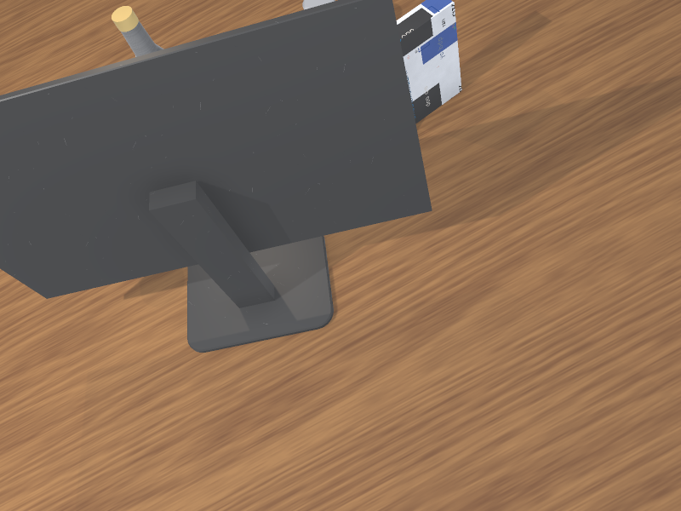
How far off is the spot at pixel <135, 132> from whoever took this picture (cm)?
60.9
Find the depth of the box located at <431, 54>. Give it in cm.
91.2
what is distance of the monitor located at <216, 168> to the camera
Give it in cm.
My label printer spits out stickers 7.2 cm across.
67.1
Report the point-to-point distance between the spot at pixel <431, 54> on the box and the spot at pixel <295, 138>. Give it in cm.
36.6
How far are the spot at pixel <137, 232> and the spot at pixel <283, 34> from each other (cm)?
34.3
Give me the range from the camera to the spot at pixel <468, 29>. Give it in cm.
107.8
